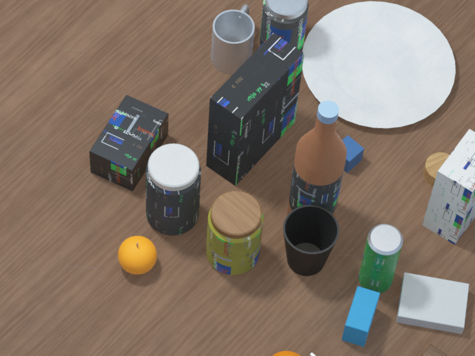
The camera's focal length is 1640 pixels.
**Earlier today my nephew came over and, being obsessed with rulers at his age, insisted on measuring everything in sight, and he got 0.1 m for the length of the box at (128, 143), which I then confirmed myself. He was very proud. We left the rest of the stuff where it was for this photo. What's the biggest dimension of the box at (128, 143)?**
0.1 m.

